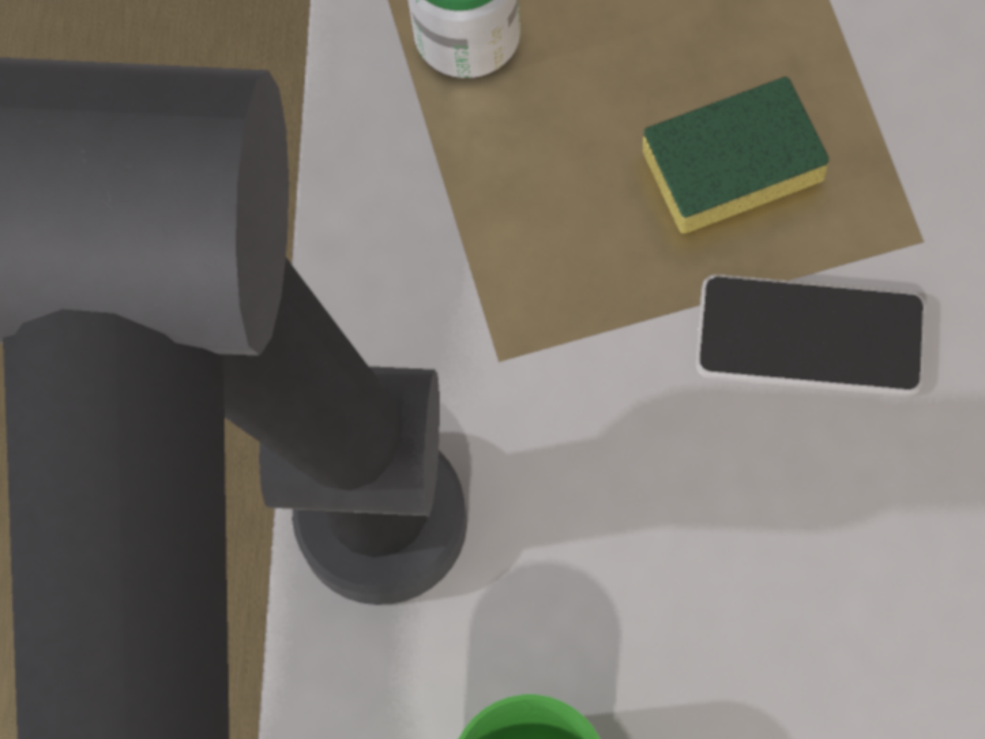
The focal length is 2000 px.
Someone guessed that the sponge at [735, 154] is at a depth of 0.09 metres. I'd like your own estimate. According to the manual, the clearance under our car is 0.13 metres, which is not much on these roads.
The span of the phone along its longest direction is 0.14 metres.
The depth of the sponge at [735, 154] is 1.27 metres.
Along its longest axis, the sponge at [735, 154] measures 0.11 metres.
